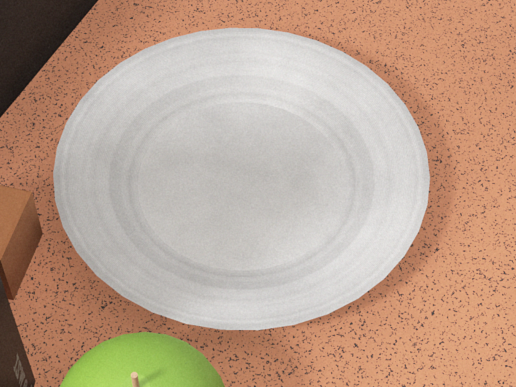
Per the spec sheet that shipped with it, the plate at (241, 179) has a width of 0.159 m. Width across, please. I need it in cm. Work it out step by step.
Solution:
True span = 15.9 cm (your figure)
No estimate is needed, so the answer is 15.9 cm.
